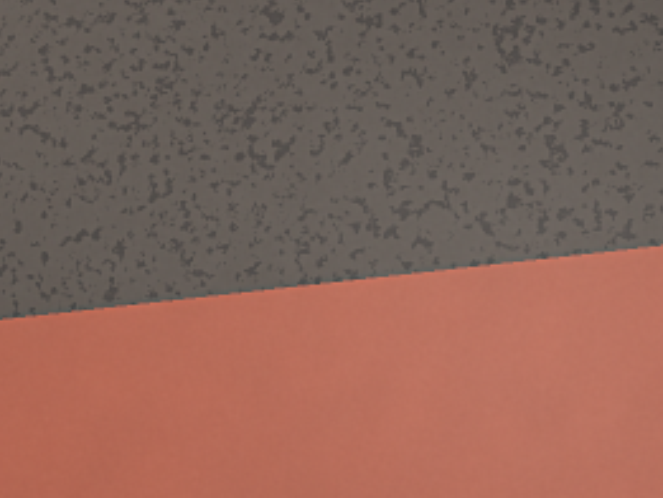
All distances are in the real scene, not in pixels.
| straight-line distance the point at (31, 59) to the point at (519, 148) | 128 millimetres. |
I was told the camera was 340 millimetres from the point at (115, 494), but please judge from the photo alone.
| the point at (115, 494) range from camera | 320 millimetres. |
